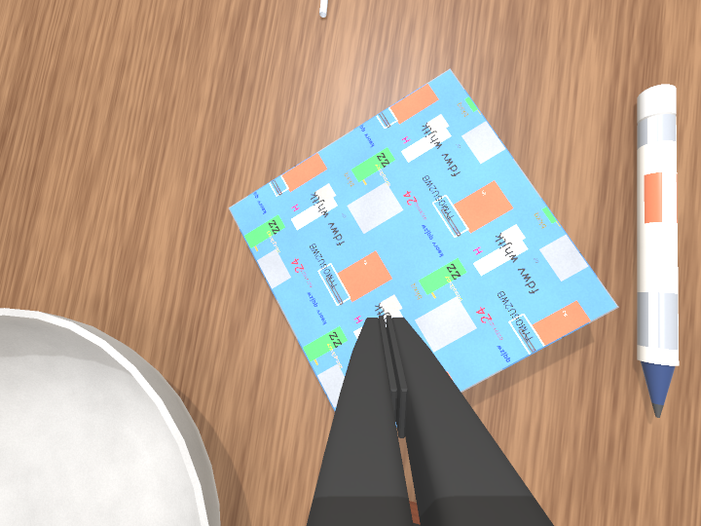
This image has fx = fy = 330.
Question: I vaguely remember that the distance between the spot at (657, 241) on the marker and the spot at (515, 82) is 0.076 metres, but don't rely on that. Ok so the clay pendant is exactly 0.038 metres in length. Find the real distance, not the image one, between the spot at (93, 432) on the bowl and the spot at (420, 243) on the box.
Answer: about 0.199 metres

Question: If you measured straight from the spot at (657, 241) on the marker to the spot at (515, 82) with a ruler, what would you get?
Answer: about 0.098 metres

